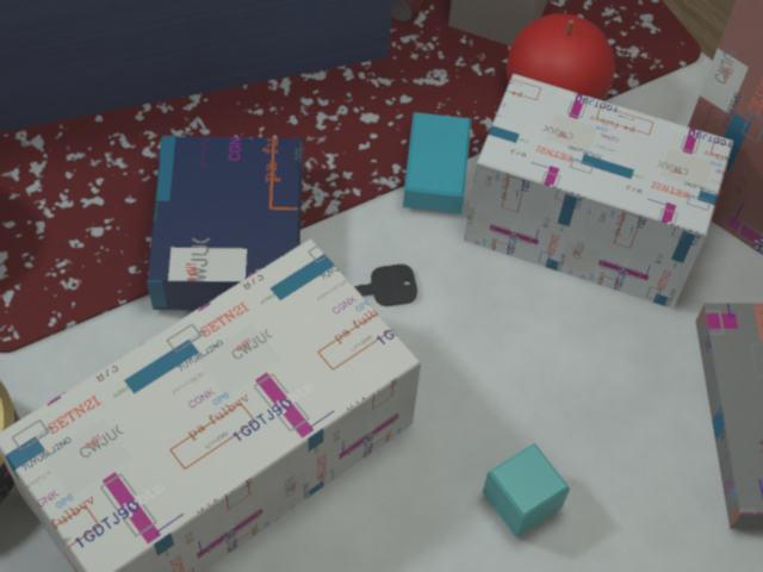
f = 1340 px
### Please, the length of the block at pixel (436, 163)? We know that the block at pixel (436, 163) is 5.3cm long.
5.3cm, going by the figure you gave.

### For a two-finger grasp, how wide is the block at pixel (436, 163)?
3.1cm

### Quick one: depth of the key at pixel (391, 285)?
67.7cm from the camera.

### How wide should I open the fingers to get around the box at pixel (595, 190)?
11.1cm wide.

